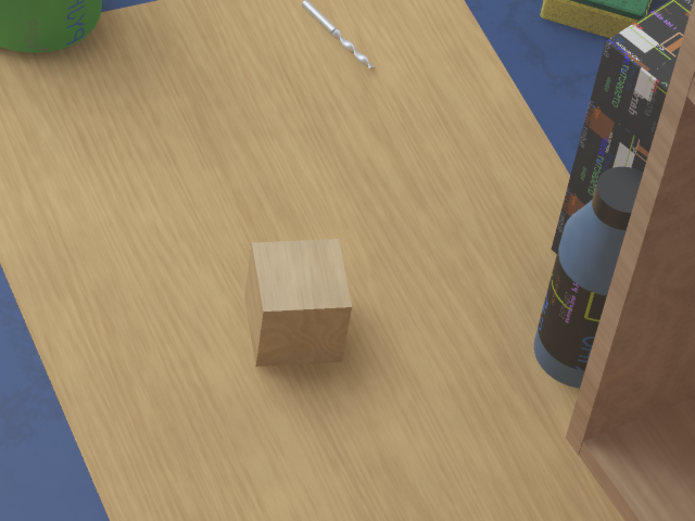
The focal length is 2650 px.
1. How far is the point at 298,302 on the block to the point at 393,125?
About 0.18 m
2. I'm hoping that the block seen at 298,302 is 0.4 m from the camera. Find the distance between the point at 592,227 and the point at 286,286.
About 0.16 m
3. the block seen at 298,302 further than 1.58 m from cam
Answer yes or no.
No
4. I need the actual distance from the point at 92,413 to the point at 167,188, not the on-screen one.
About 0.16 m
